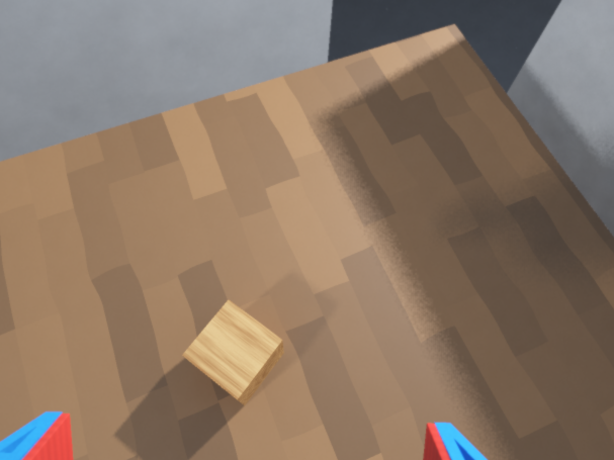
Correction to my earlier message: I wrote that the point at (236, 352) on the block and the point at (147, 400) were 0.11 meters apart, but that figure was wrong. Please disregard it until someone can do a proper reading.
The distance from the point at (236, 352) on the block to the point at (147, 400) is 0.06 meters.
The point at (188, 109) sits 0.33 meters from the camera.
